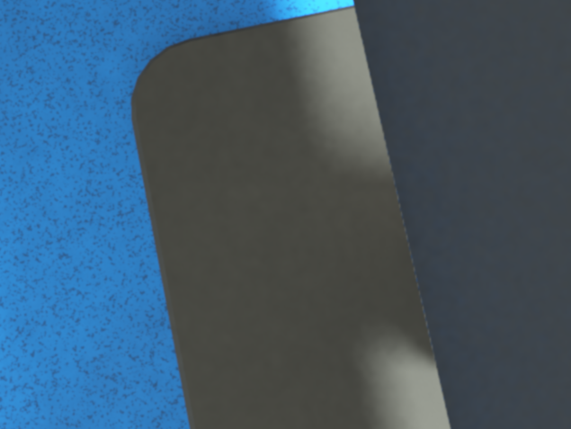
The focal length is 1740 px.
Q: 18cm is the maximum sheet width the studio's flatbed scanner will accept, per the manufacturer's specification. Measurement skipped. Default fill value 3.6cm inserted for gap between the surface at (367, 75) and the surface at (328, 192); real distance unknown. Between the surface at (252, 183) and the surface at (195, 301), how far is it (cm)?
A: 4.6
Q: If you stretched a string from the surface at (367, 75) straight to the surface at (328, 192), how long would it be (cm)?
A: 4.5
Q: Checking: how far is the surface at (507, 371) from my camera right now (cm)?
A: 32.2
